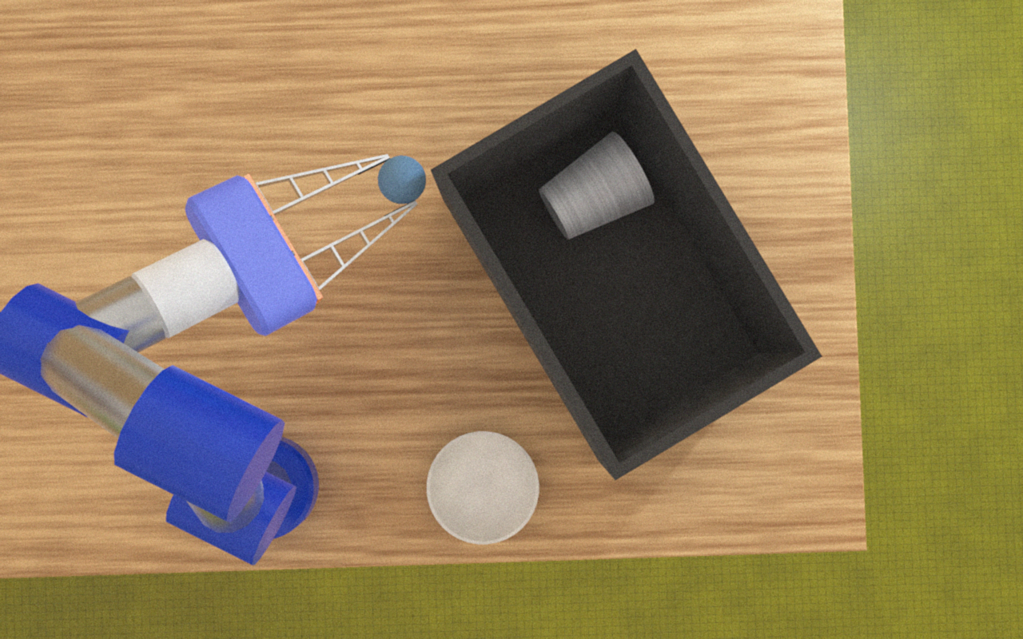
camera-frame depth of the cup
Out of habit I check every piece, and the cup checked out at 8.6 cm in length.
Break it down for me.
Physical span ~ 8.6 cm, as given
Edges: (549, 213), (639, 163)
Span in the image = sqrt((639 - 549)**2 + (213 - 163)**2) = 103 px
Focal length ~ 1070 px
Depth = focal length * physical span / span in the image = 1070 * 8.6 / 103 = 89.3 cm
